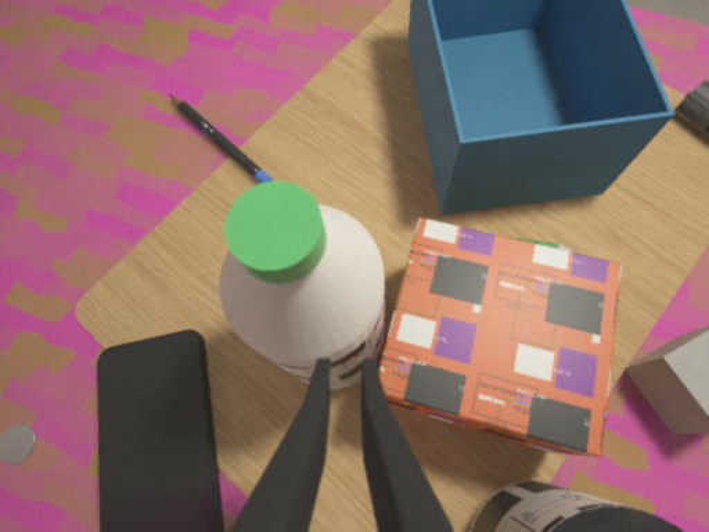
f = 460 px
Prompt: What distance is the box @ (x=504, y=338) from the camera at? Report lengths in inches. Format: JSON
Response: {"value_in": 8.7}

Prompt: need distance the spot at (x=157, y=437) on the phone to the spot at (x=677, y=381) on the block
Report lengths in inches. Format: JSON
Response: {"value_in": 11.4}

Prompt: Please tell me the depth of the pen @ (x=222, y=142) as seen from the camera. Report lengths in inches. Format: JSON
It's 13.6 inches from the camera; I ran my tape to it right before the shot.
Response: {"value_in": 13.6}

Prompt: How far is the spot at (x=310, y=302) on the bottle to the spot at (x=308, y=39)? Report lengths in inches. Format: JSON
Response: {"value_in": 11.9}

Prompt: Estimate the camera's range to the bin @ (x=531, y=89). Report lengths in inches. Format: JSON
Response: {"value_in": 13.9}

